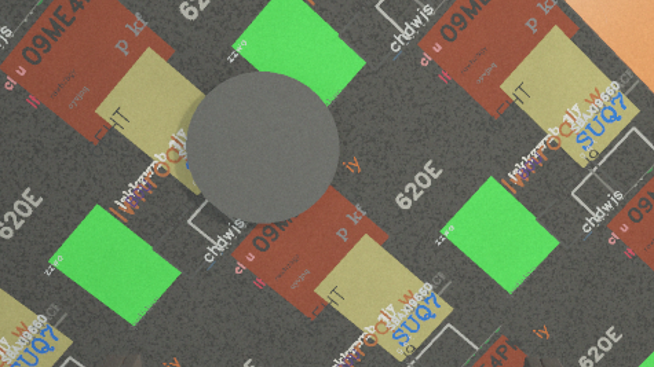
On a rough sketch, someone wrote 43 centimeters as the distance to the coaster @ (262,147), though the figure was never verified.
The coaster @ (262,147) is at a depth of 35 centimeters.
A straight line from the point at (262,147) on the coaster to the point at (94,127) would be 10 centimeters long.
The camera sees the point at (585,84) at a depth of 37 centimeters.
